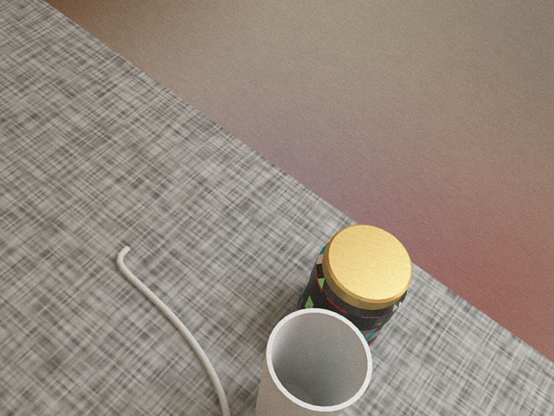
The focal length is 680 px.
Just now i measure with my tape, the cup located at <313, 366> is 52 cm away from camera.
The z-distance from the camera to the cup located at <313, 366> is 52 cm.
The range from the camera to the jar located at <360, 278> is 50.7 cm.
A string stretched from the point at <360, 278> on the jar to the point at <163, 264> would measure 18.3 cm.
